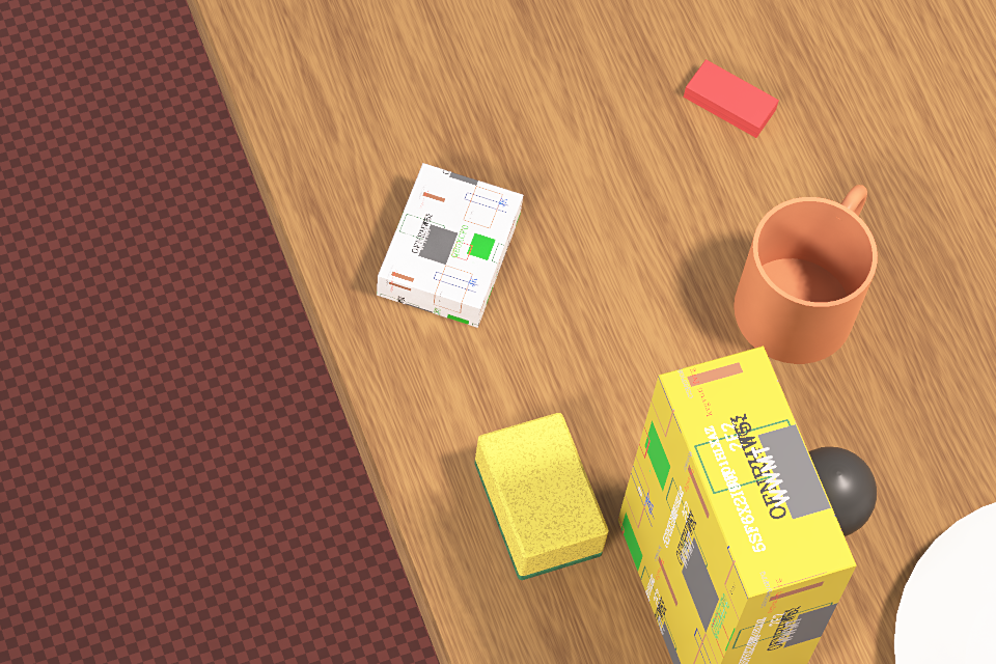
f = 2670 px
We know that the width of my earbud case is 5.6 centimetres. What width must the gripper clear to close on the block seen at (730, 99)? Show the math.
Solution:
Distance from the camera ≈ 179.4 cm
Edge pixels: (720, 117), (741, 79)
Apparent size = √((741 - 720)² + (117 - 79)²) = 43 px
Physical size = distance from the camera · apparent size / focal length = 179.4 · 43 / 2670 = 2.9 cm
